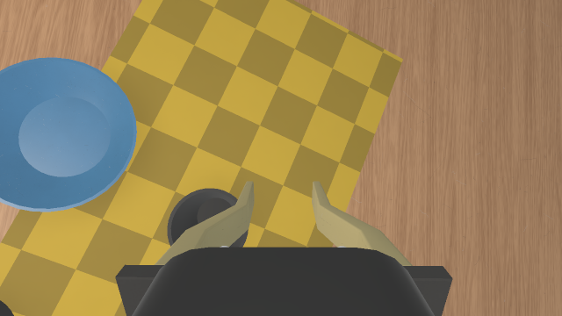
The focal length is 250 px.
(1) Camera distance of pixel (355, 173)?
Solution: 32.4 cm
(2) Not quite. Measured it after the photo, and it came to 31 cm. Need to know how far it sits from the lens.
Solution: 31 cm
